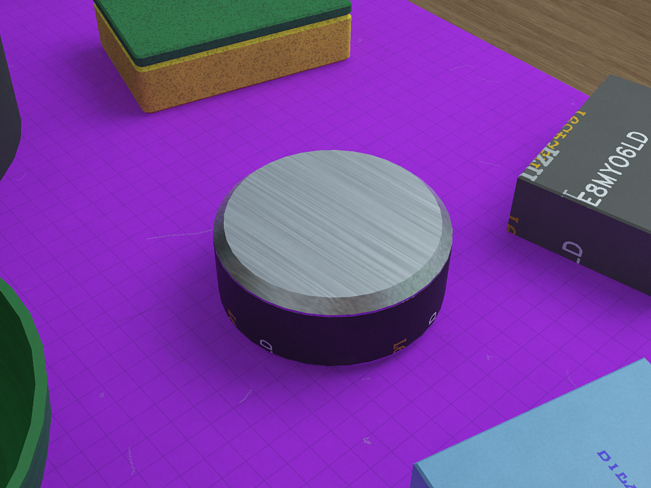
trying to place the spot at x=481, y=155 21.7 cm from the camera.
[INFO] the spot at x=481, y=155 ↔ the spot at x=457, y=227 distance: 5 cm
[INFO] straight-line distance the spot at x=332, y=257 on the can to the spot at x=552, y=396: 8.8 cm
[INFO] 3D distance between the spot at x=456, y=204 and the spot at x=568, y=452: 14 cm
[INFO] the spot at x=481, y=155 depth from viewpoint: 39.4 cm
